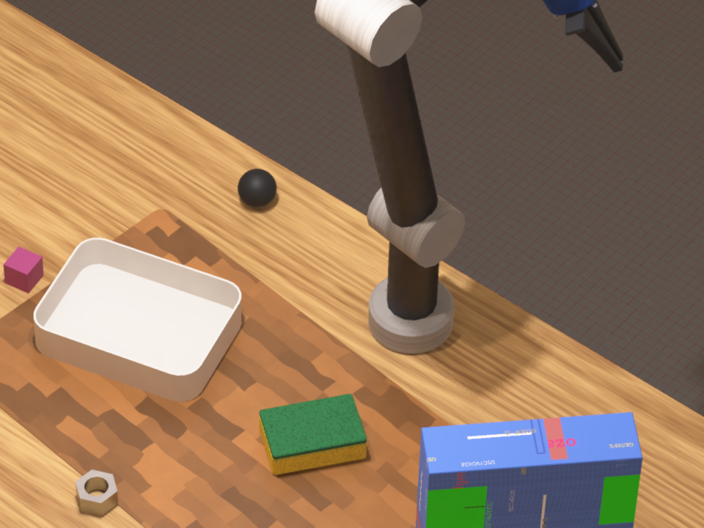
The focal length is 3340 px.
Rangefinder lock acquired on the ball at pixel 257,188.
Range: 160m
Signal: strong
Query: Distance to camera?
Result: Roughly 3.61m. The 160m figure must have the wrong number or unit.
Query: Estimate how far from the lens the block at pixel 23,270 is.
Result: Roughly 3.54m from the viewpoint.
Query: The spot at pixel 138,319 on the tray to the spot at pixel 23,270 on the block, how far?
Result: I get 0.13m.
